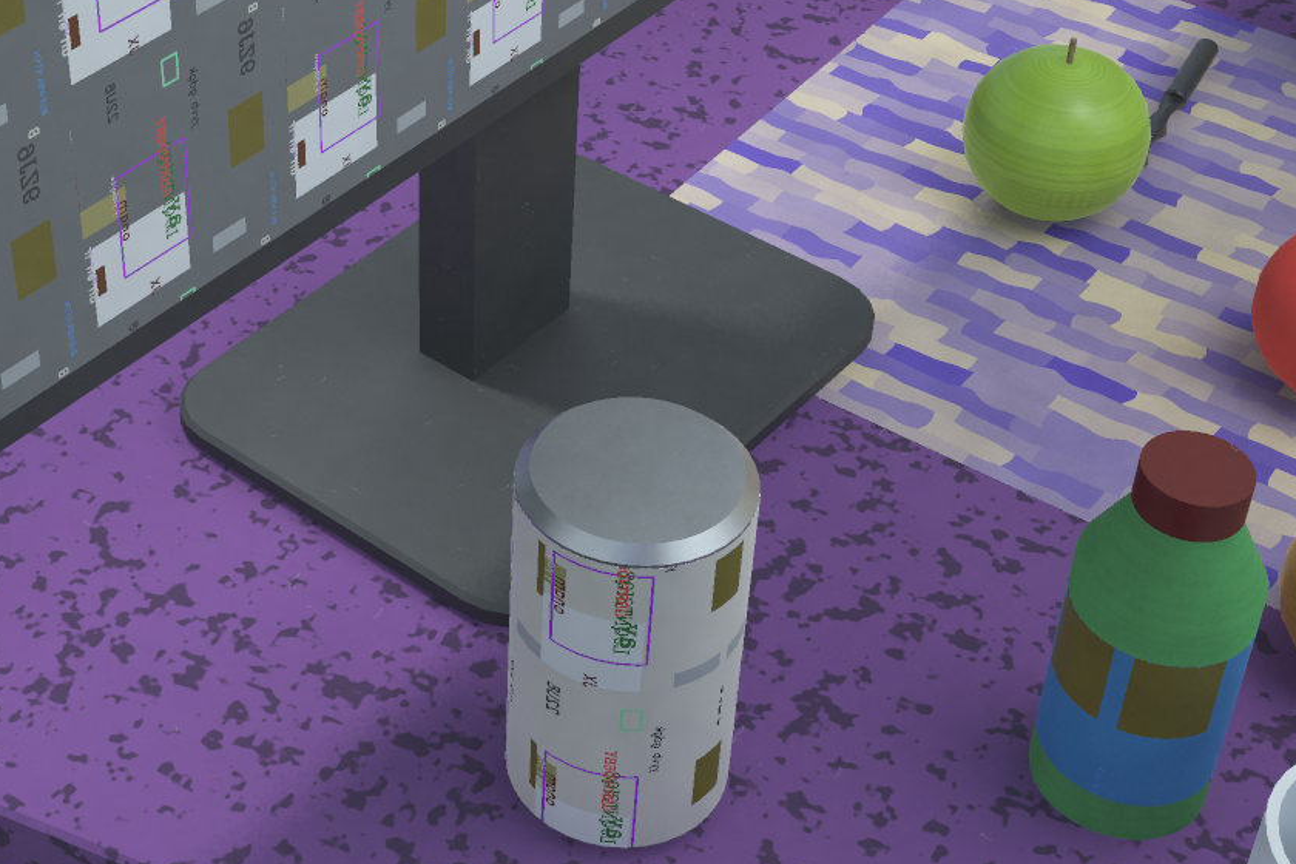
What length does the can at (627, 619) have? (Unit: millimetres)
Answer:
about 132 millimeters
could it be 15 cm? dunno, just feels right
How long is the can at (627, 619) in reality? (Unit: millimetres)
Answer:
about 132 millimeters
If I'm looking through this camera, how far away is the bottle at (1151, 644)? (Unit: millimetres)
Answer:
about 634 millimeters
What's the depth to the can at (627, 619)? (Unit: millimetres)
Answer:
about 618 millimeters
